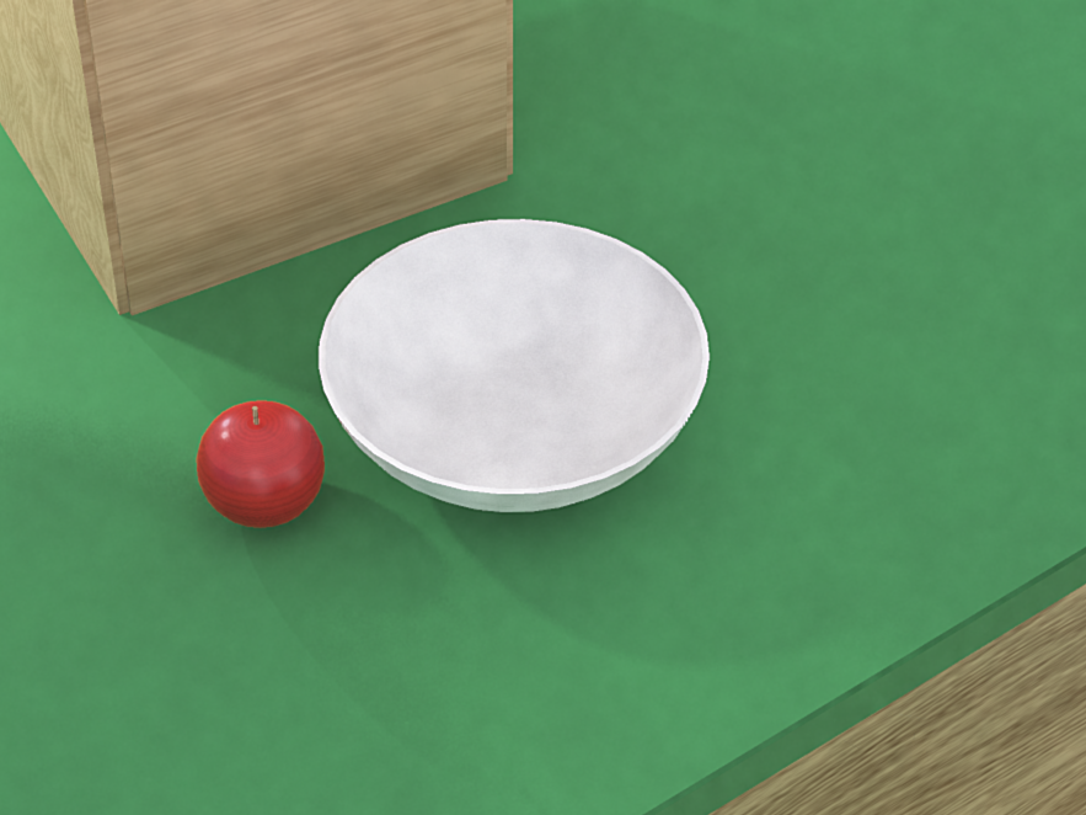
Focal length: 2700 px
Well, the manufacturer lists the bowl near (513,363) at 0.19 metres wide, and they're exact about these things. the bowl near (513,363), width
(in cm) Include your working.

Real span = 19.0 cm (as stated)
So the width is 19.0 cm.
